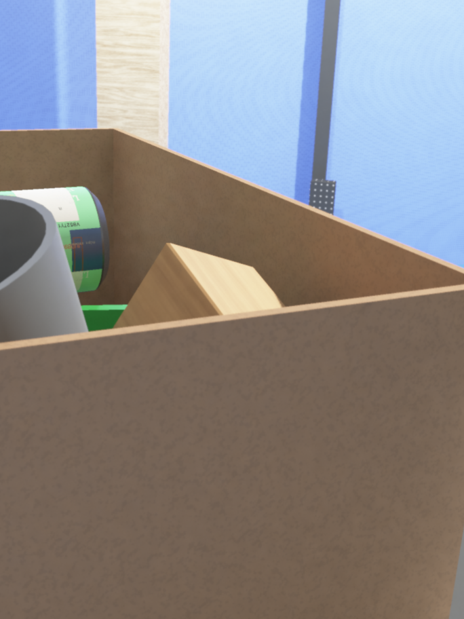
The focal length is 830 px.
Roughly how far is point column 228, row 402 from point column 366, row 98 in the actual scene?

120.2 inches.

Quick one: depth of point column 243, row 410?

9.3 inches.

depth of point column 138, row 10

97.6 inches.

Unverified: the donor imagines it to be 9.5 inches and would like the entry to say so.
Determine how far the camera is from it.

97.6 inches.

